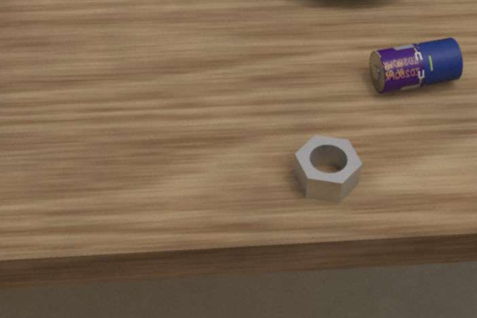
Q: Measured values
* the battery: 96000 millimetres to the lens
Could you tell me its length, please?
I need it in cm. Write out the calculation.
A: 96000 millimetres can't be right, so I'll go by the picture.
Distance from the camera ≈ 62.9 cm
Opposite edges: (370, 73), (462, 57)
Apparent size = √((462 − 370)² + (73 − 57)²) = 93 px
Focal length ≈ 1060 px
Real size = distance from the camera × apparent size ÷ focal length = 62.9 × 93 ÷ 1060 = 5.5 cm
